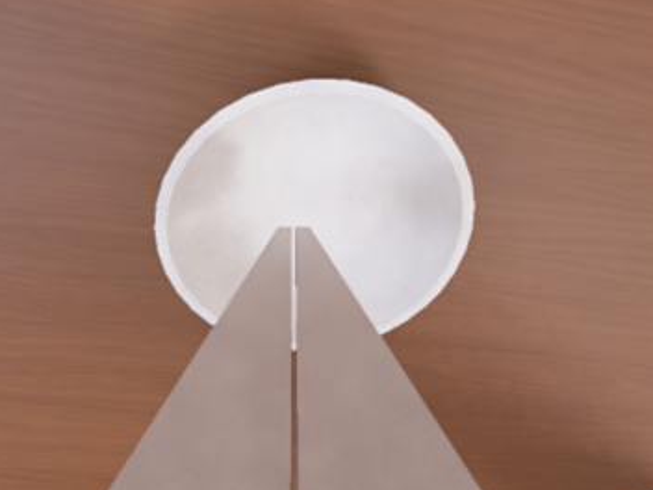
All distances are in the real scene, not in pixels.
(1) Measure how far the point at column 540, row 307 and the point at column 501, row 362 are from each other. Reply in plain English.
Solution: From the point at column 540, row 307 to the point at column 501, row 362 it is 33 millimetres.
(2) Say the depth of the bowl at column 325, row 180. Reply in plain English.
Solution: The distance between the lens and the bowl at column 325, row 180 is 141 millimetres.
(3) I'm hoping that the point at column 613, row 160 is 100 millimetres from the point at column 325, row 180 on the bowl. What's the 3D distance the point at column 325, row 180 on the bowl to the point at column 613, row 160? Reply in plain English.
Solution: From the point at column 325, row 180 on the bowl to the point at column 613, row 160 it is 96 millimetres.
